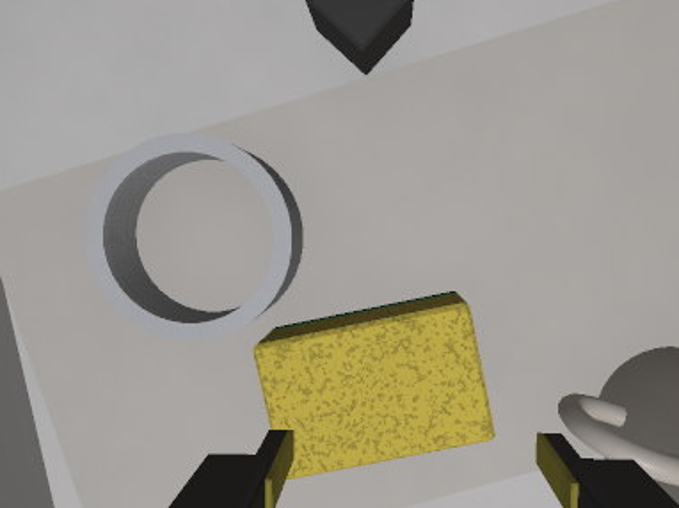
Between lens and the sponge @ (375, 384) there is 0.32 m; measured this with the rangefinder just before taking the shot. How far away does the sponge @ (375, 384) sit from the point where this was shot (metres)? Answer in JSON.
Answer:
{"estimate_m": 0.32}
